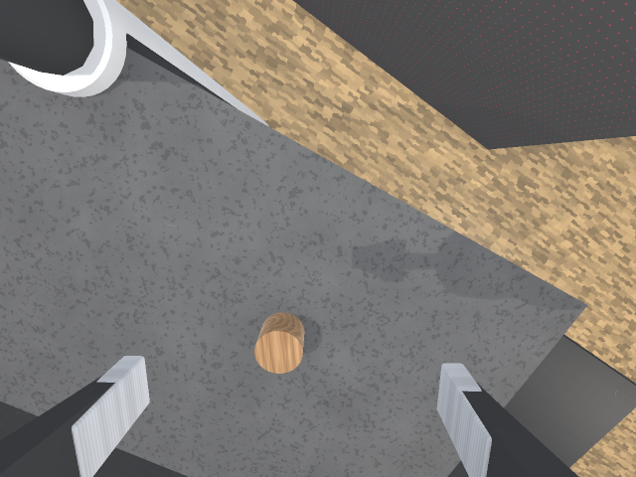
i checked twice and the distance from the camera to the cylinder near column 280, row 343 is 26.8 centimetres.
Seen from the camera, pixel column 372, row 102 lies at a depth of 96.3 centimetres.
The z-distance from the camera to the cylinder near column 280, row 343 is 26.8 centimetres.
